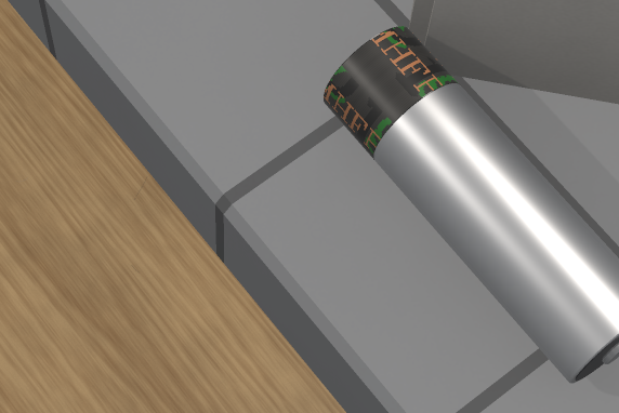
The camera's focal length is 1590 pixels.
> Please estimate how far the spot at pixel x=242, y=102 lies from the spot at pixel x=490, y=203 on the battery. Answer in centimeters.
approx. 5.7 centimeters
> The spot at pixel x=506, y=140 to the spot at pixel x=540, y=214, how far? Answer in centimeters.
approx. 1.7 centimeters
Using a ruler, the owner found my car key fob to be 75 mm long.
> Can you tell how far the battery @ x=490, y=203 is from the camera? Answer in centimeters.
approx. 28.1 centimeters
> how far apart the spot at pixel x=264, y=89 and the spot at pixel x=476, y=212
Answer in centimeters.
approx. 5.4 centimeters
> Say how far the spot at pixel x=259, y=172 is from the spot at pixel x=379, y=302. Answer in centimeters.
approx. 3.4 centimeters
